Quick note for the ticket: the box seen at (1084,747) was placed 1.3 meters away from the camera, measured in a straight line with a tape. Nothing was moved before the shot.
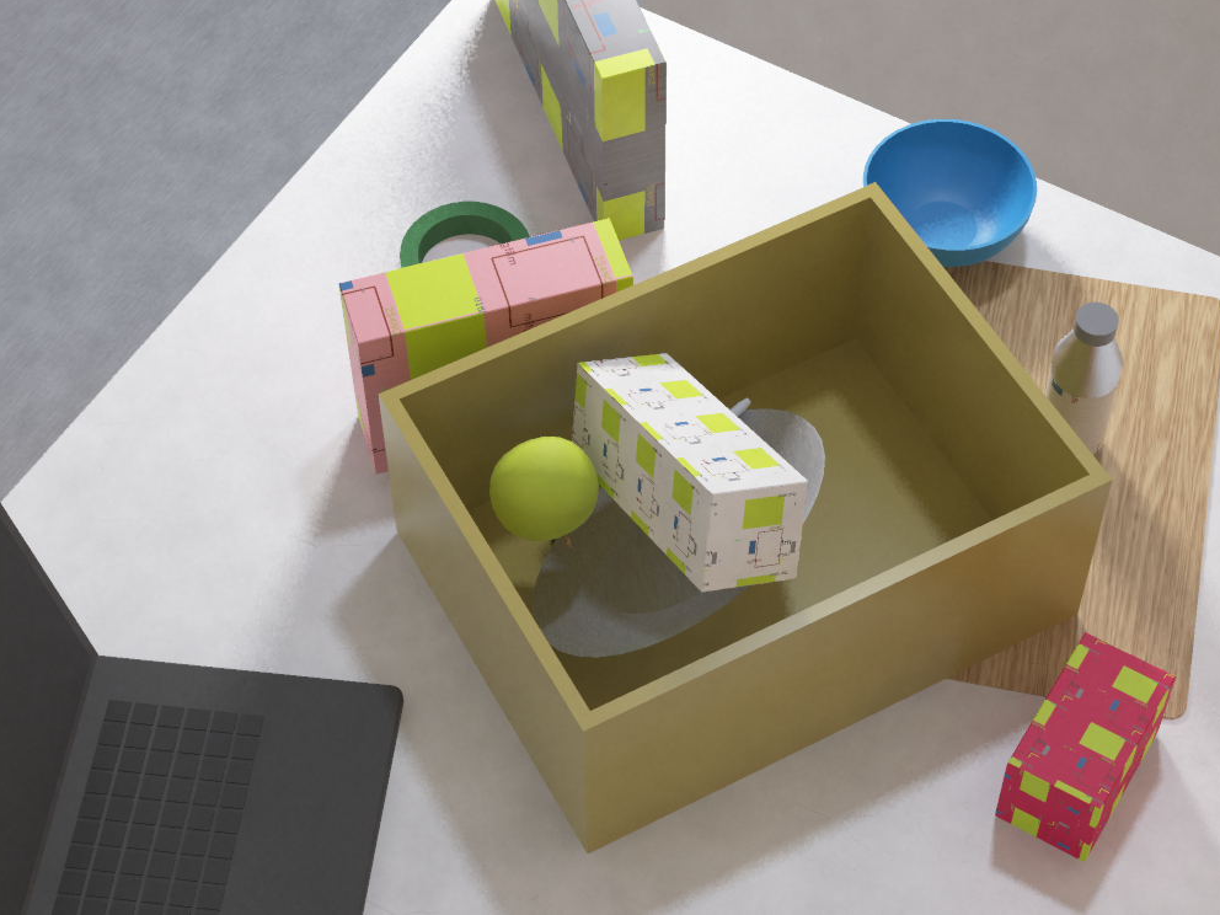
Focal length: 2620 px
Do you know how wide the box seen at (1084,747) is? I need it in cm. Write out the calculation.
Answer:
Distance = 130.0 cm (given)
Endpoints: (1034, 717), (1133, 773)
Apparent span = √((1133 - 1034)² + (773 - 717)²) = 114 px
True span = distance · apparent span / focal length = 130.0 · 114 / 2620 = 5.7 cm
